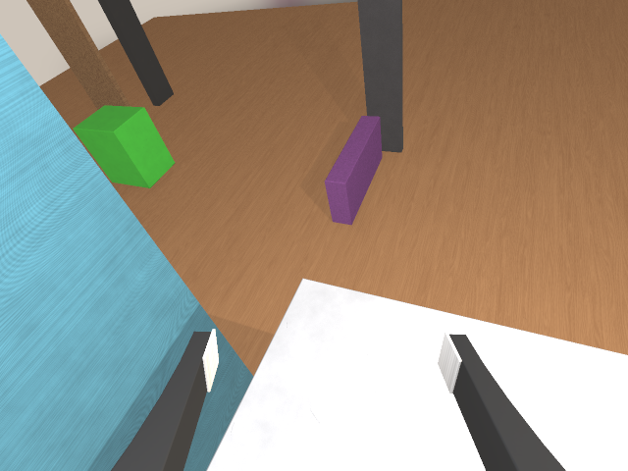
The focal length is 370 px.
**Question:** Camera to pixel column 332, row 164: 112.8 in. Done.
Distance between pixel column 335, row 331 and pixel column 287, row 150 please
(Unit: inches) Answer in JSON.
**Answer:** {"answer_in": 100.8}

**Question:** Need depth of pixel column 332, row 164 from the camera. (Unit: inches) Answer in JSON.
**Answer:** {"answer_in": 112.8}

